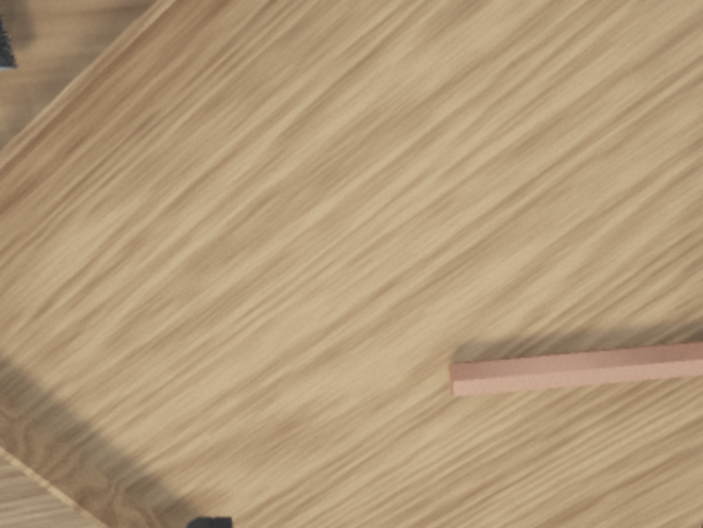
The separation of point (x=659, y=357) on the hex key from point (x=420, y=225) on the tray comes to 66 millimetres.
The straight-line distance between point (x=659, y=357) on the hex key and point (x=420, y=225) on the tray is 66 millimetres.
